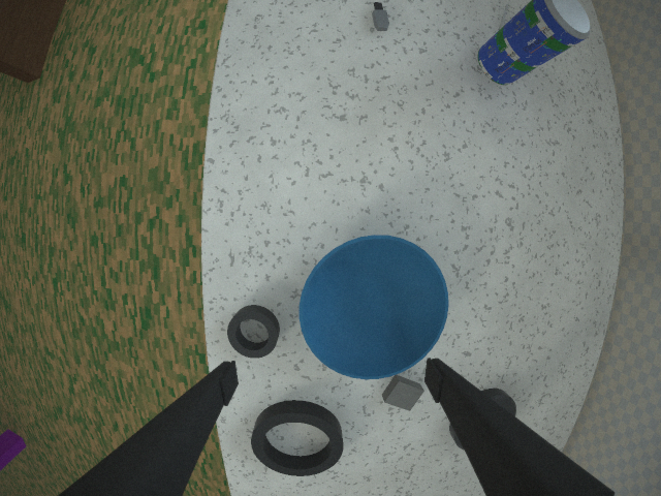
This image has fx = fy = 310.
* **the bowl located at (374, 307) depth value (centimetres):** 29.1
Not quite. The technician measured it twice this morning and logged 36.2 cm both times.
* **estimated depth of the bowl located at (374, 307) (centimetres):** 36.2
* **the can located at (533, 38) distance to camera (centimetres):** 22.1
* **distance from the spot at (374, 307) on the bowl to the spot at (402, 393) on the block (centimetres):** 12.4
